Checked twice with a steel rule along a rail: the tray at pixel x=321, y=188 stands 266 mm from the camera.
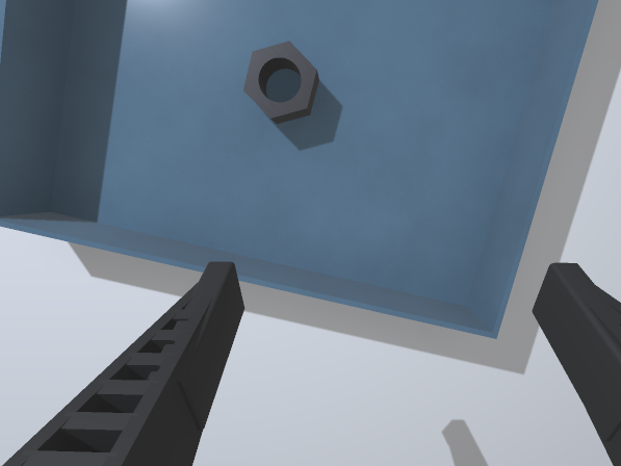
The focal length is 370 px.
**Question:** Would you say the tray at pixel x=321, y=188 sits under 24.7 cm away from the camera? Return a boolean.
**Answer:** False

